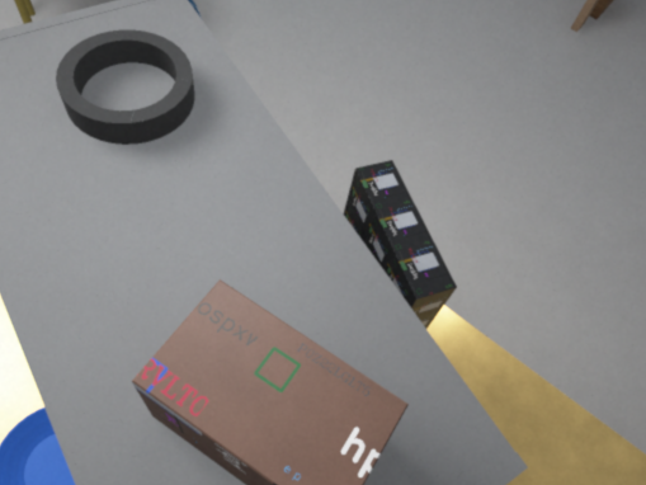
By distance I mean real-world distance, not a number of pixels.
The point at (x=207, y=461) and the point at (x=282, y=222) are 6.7in apart.
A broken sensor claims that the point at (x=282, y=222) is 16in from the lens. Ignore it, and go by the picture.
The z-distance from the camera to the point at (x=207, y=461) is 13.1in.
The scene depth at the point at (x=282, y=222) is 16.5in.
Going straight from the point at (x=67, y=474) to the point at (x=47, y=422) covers 3in.
